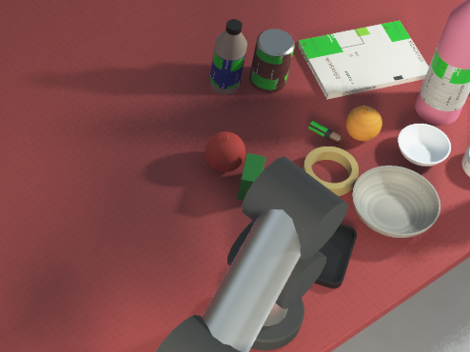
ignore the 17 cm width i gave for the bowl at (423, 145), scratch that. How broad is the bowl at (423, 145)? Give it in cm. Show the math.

Distance ≈ 203.9 cm
Opposite edges: (399, 145), (450, 145)
Apparent size = 450 − 399 = 51 px
Focal length ≈ 1060 px
True size = distance × apparent size / focal length = 203.9 × 51 / 1060 = 9.8 cm
